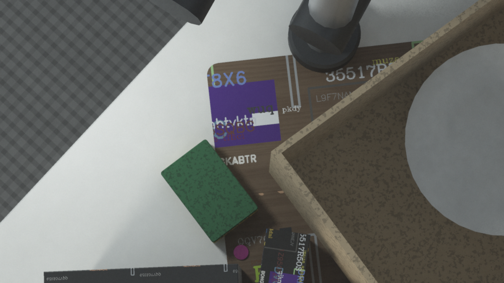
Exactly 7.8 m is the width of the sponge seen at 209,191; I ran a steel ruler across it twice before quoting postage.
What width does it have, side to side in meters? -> It looks closer to 0.07 m, so I'd double-check that 7.8 m.
